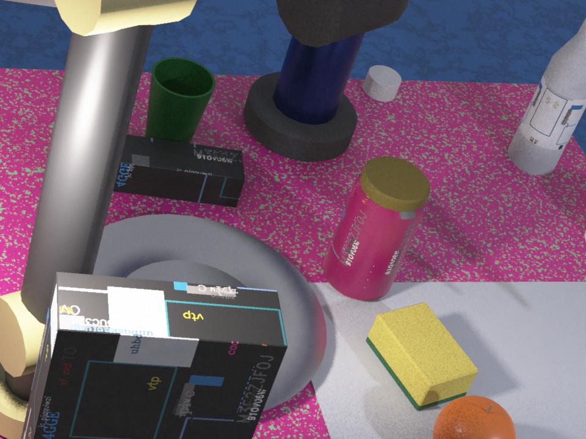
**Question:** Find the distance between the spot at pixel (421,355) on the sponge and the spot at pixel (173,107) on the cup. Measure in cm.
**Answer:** The distance is about 36.7 centimetres.

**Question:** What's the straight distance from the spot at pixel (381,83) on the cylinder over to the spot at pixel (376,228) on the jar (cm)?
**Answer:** Around 37.1 centimetres.

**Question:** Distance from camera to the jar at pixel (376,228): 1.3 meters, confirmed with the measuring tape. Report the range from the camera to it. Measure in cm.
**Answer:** The camera is 130 centimetres from the jar at pixel (376,228).

